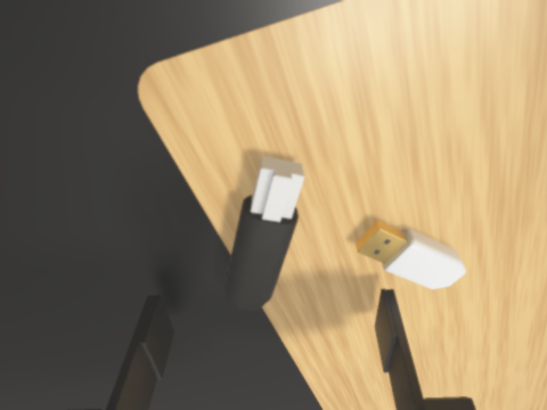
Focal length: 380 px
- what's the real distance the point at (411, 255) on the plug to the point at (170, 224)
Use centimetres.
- about 7.8 centimeters
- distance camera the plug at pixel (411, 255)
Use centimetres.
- about 12 centimeters
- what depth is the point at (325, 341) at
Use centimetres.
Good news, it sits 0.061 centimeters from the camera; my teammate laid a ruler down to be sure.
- Roughly 16.6 centimeters. The 0.061 centimeters figure must have the wrong number or unit.
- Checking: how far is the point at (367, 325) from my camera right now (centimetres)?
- about 15.9 centimeters
